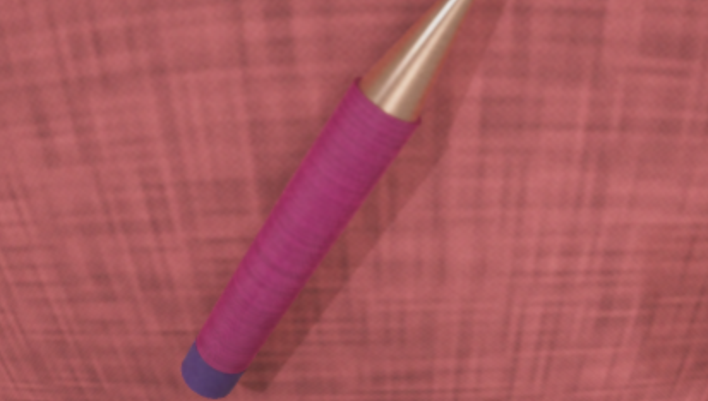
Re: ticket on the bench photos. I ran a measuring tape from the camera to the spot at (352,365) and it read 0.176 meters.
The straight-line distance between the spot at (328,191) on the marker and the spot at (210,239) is 0.042 meters.
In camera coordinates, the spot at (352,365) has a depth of 0.176 meters.
